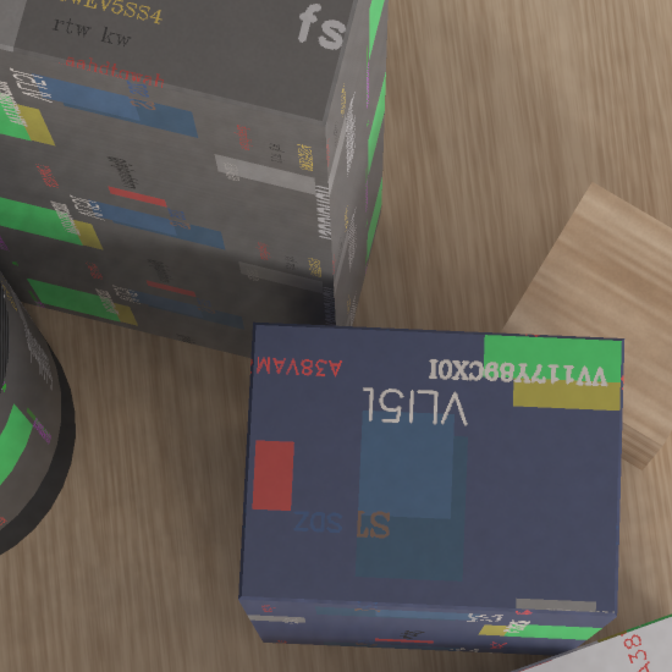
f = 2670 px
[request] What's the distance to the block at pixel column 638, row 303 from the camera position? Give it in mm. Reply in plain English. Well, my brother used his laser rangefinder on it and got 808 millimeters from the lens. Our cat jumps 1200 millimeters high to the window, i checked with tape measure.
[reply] Along the camera's viewing axis, the block at pixel column 638, row 303 is 808 millimeters out.
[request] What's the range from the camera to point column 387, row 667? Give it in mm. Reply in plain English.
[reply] The range from the camera to point column 387, row 667 is 848 millimeters.
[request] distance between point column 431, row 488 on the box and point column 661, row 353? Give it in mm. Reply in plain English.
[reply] A straight line from point column 431, row 488 on the box to point column 661, row 353 would be 148 millimeters long.
